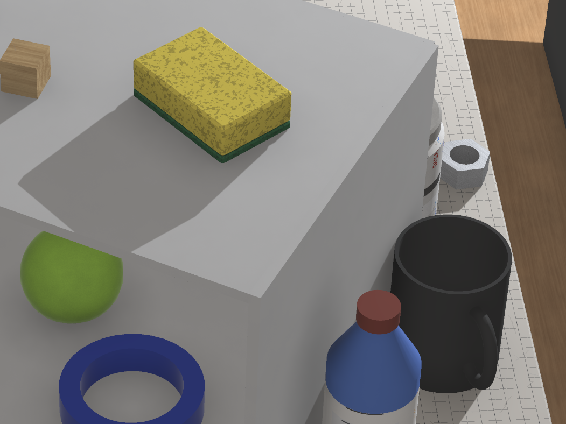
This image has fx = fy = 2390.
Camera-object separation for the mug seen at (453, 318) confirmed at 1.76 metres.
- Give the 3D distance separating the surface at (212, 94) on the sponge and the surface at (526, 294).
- Approx. 1.29 metres
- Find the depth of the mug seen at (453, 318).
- 1.76 metres
